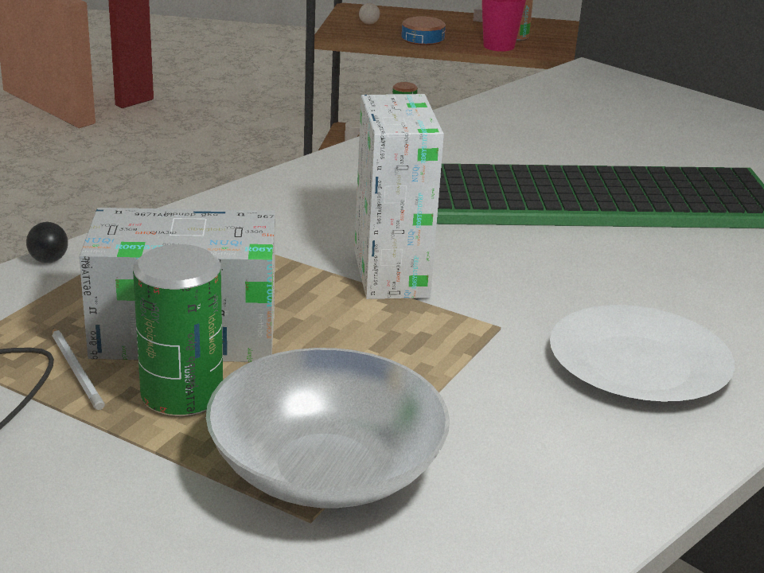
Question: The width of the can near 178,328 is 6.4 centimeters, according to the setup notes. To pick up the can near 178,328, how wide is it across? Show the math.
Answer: Physical size = 6.4 cm (as stated)
There's nothing to calculate: the width is 6.4 cm.
